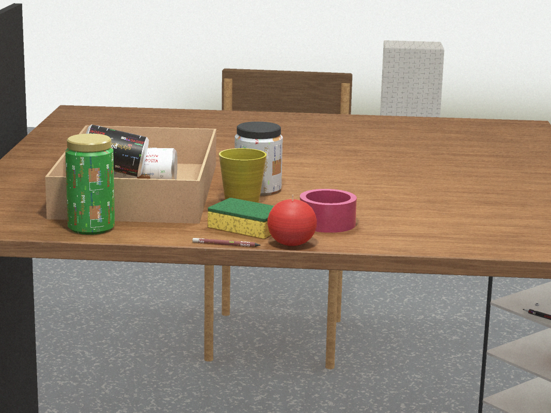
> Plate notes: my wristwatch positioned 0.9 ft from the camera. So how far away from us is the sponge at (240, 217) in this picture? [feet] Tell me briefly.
6.4 ft, roughly.
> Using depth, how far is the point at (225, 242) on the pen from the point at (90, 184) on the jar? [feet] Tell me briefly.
Around 0.8 ft, point to point.
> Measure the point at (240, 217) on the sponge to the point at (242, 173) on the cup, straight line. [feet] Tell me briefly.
Close to 0.4 ft.
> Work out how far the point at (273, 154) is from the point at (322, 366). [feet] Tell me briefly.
I get 5.4 ft.
